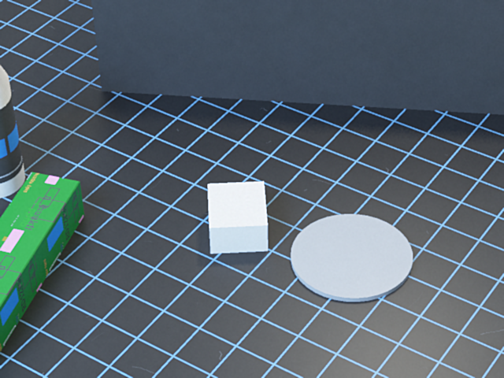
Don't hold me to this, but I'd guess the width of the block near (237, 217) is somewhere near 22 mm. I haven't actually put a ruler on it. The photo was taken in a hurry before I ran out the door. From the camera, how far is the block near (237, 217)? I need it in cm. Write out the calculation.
True size ≈ 4.5 cm
Edge pixels: (209, 218), (266, 216)
Size in the image = √((266 - 209)² + (218 - 216)²) = 57 px
Focal length ≈ 1320 px
Distance = focal length · true size / size in the image = 1320 · 4.5 / 57 = 104.2 cm
